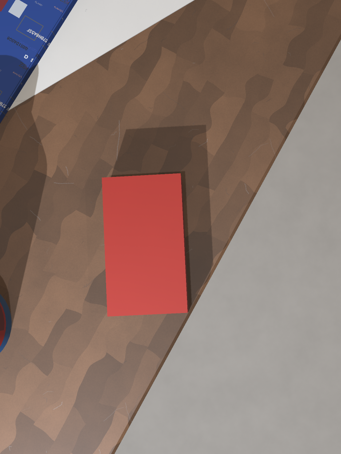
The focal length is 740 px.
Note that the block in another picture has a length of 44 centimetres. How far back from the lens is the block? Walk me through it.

Physical span ≈ 9.2 cm
Opposite edges: (141, 175), (148, 314)
Span in pixels = √((148 - 141)² + (314 - 175)²) = 139 px
Distance = focal length × physical span / span in pixels = 740 × 9.2 / 139 = 49.0 cm
